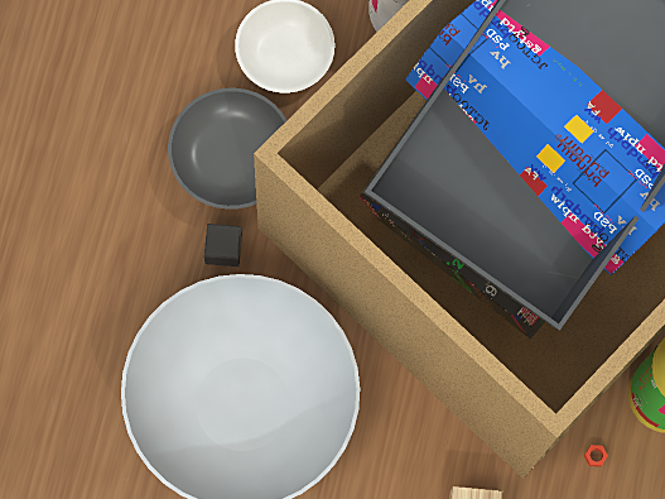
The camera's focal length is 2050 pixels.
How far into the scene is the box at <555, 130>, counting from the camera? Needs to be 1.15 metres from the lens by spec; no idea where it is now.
Depth: 1.49 metres.
